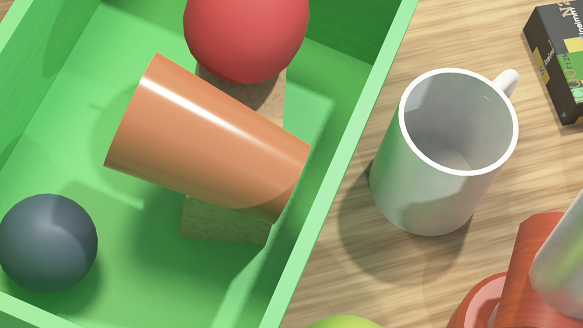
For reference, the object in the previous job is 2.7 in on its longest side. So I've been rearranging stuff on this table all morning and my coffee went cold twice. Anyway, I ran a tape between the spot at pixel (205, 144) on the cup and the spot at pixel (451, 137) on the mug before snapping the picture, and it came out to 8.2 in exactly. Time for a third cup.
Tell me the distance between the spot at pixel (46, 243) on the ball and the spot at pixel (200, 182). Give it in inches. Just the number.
3.6
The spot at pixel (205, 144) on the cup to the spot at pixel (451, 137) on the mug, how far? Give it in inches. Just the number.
8.2
